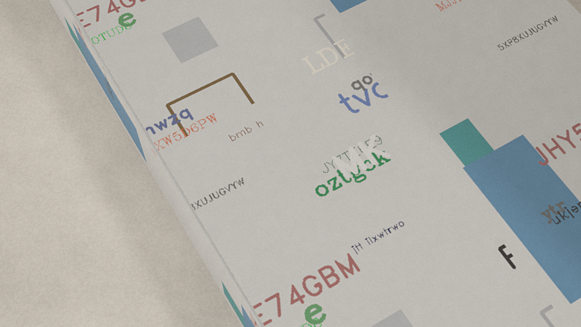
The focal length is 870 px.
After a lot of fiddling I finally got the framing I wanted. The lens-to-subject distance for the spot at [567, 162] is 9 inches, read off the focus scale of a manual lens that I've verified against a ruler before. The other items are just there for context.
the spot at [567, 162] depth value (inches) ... 9
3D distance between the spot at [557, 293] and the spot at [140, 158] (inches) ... 5
